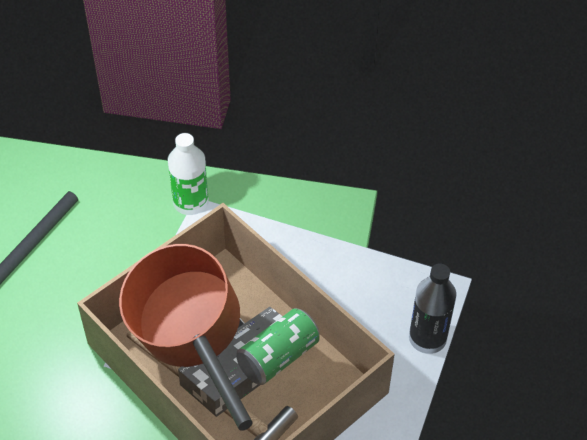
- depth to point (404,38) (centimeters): 357
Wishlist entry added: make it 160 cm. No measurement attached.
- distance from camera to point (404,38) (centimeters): 357
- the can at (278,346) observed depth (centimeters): 168
